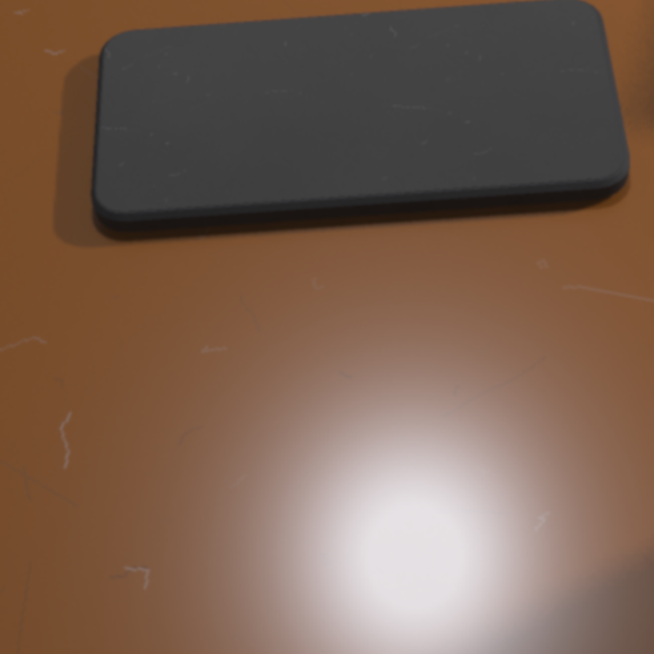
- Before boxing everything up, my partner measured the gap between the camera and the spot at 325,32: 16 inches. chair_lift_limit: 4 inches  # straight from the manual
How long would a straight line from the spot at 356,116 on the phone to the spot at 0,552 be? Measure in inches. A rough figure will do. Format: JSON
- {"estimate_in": 6}
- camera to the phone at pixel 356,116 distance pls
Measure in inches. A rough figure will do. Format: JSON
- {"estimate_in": 15}
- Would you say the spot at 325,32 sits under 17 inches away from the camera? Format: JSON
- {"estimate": true}
